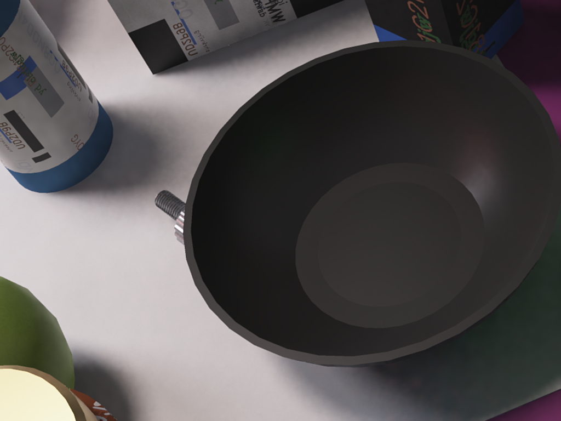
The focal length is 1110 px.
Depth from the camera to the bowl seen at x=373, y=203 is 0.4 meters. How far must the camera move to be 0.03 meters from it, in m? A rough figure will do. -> It works out to 0.37 meters.
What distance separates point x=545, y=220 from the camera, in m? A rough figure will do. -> 0.34 meters from the camera.
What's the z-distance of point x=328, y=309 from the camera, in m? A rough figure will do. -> That's 0.38 meters.
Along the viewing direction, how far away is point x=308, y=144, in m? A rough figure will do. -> It's 0.41 meters away.
